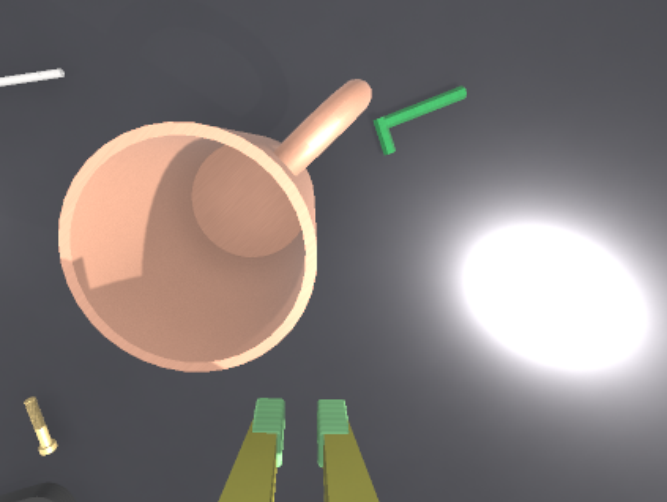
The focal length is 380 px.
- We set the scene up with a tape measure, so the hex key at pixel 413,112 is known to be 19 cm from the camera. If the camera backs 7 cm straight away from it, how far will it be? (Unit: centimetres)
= 26
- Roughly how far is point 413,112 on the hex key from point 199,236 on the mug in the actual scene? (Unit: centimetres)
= 12.3
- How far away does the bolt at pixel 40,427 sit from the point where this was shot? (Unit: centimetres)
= 22.4
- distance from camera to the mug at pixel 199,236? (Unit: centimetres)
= 19.3
